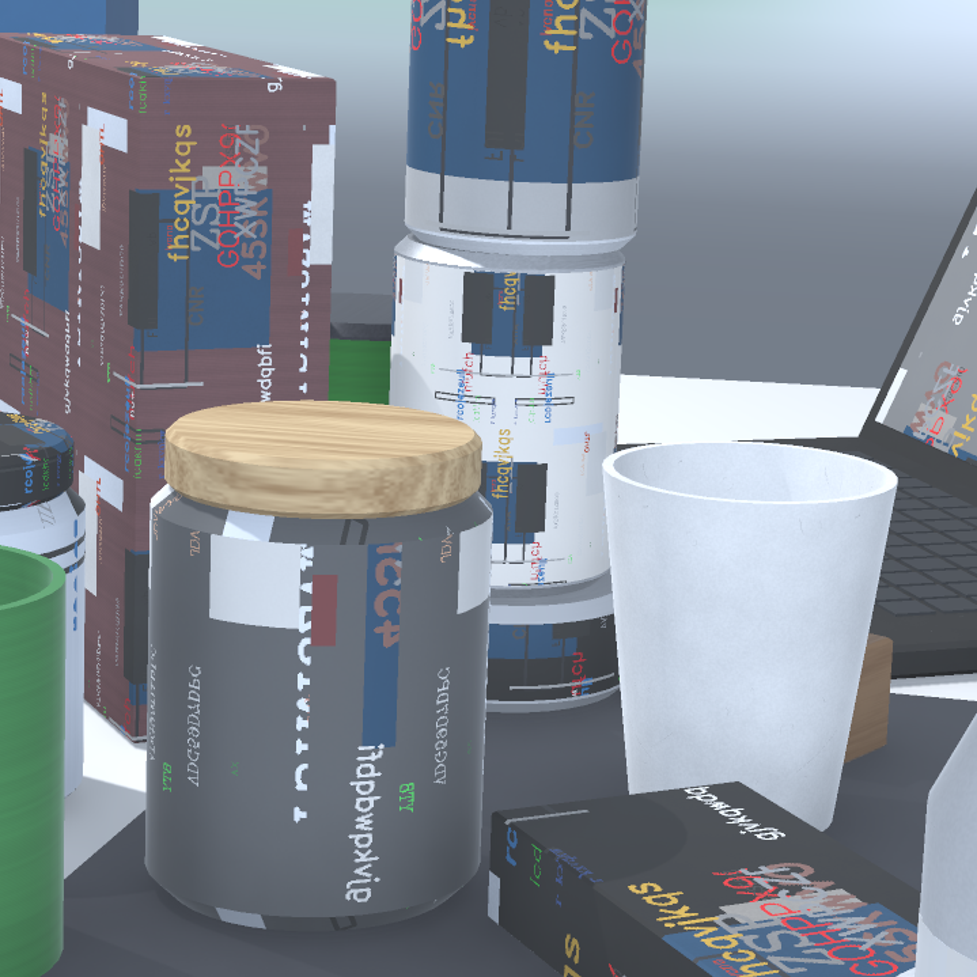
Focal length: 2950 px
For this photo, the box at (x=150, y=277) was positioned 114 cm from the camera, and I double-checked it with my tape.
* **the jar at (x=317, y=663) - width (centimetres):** 11.3
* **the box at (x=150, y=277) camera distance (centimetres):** 114
